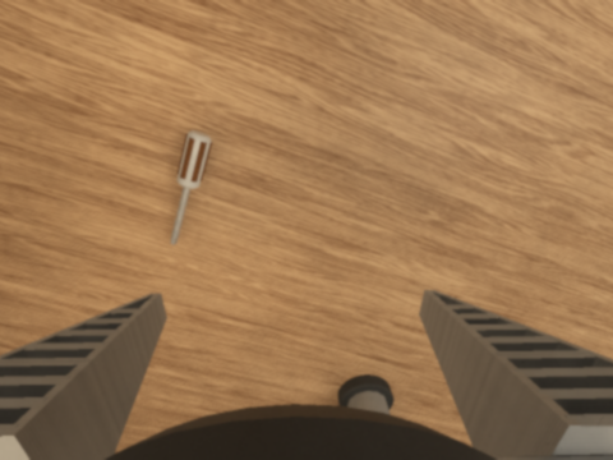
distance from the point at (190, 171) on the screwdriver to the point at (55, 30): 17.7 centimeters.
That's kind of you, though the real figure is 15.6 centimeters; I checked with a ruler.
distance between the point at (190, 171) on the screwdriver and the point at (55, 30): 15.6 centimeters.
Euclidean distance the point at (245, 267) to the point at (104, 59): 23.9 centimeters.
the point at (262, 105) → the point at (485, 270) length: 32.1 centimeters.
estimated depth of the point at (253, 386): 42.5 centimeters.
